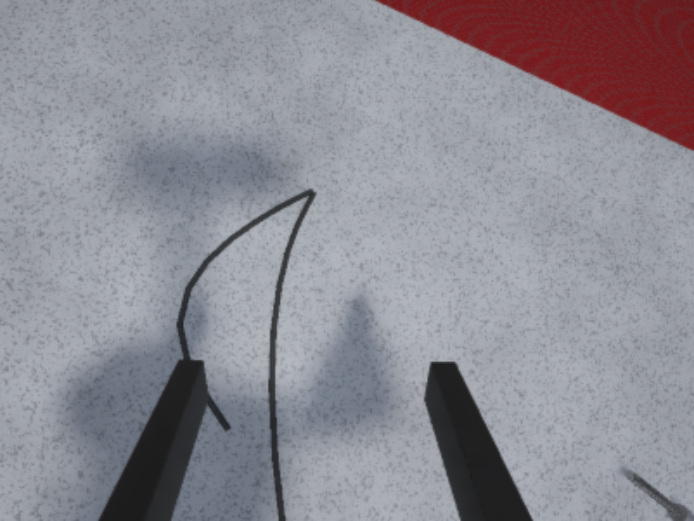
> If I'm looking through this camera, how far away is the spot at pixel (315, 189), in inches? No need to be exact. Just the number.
9
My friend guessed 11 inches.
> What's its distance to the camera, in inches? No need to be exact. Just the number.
9
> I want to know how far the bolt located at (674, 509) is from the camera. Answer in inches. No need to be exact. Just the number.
9
